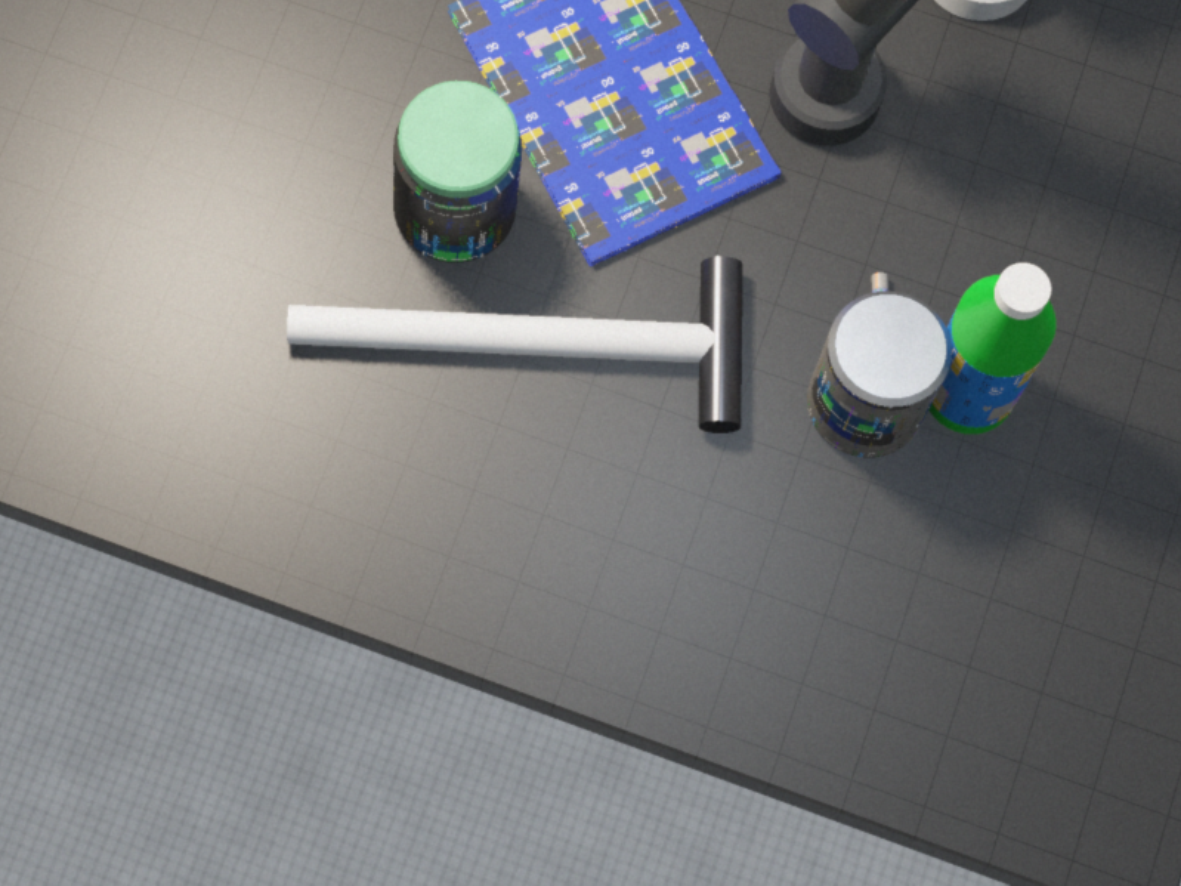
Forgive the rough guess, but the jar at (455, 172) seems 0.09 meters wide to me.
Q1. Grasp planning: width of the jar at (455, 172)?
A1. 0.08 meters

